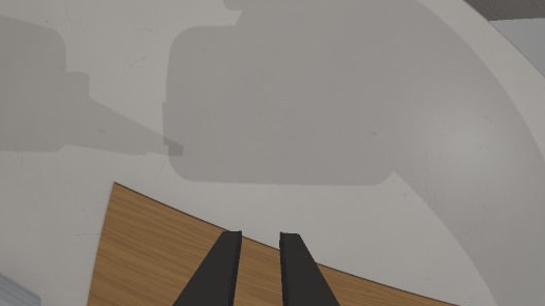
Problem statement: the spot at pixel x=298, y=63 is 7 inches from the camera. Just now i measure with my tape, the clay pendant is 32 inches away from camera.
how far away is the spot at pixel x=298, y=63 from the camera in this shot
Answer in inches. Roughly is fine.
7 inches

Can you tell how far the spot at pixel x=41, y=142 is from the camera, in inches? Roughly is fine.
Approximately 7 inches

